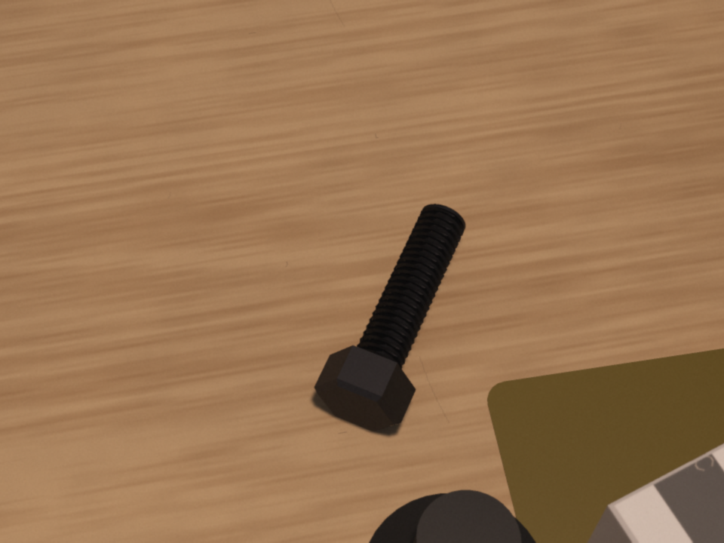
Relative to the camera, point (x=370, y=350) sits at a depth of 56.8 centimetres.
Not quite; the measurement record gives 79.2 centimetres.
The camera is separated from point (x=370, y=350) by 79.2 centimetres.
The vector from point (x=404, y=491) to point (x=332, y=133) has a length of 23.2 centimetres.
